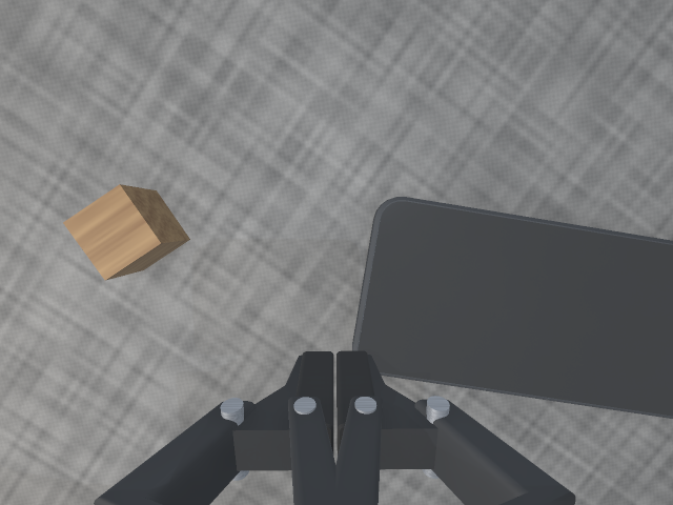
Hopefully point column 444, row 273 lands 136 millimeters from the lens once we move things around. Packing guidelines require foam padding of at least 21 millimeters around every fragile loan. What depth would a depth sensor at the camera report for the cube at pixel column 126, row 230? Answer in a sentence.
Its depth is about 119 millimeters.
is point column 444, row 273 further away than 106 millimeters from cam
yes
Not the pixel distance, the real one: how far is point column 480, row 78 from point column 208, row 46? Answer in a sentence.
It's about 113 millimeters.
